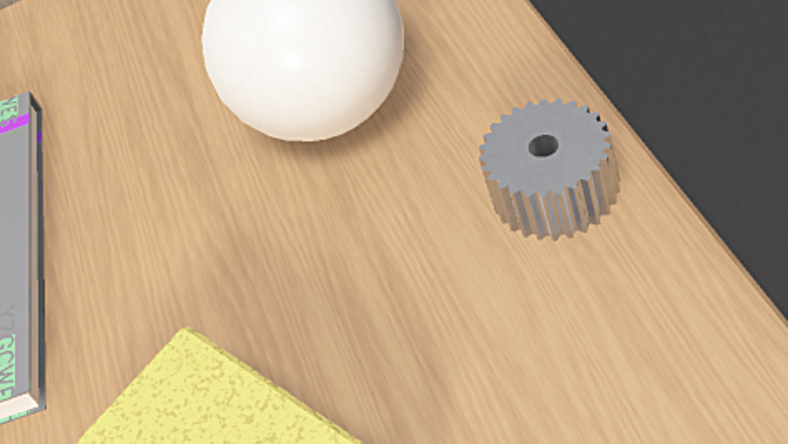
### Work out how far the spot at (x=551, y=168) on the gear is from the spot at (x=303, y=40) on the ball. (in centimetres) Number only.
8.2

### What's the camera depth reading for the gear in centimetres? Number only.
34

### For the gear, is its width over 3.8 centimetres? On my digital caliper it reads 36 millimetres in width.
nope

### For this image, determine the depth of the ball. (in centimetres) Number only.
35.6

